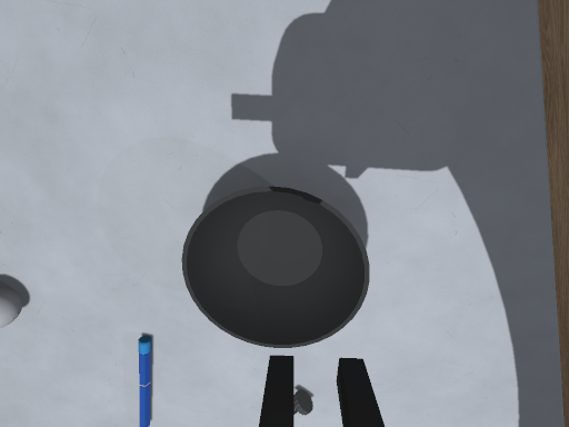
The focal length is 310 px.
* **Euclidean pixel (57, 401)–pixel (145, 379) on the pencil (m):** 0.124
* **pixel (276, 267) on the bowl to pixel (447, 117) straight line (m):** 0.148
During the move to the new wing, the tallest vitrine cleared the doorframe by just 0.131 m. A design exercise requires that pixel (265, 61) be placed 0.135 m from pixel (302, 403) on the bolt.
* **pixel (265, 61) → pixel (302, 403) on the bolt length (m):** 0.268
